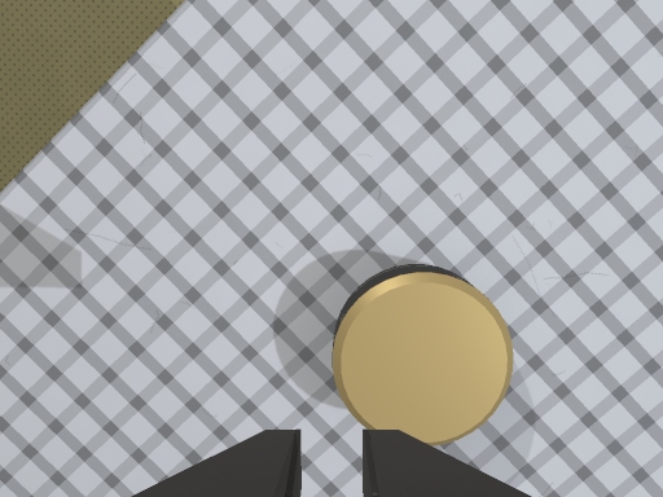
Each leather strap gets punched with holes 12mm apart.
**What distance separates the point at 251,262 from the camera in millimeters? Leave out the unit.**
277

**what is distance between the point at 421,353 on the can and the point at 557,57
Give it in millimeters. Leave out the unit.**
160

